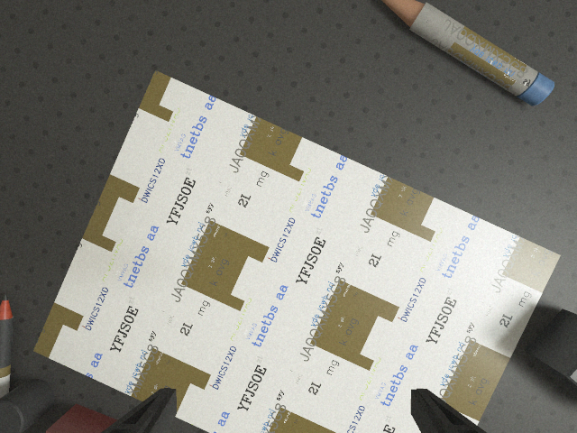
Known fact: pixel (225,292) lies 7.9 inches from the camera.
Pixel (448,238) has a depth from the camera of 7.8 inches.
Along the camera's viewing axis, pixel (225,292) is 7.9 inches out.
